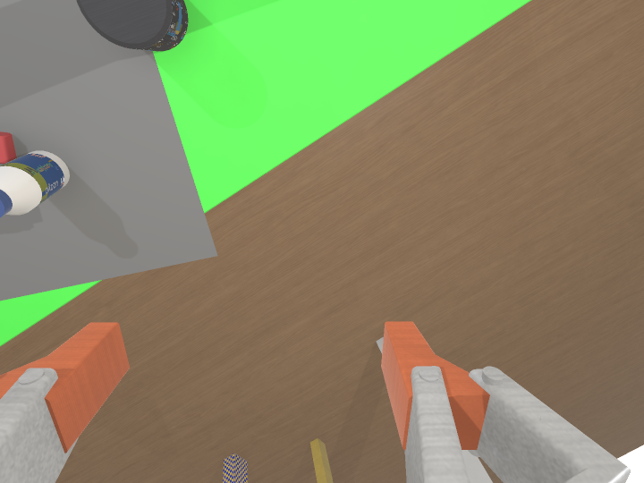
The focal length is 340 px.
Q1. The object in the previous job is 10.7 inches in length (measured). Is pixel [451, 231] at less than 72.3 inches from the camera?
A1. yep

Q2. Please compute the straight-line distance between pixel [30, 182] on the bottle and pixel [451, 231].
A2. around 59.6 inches

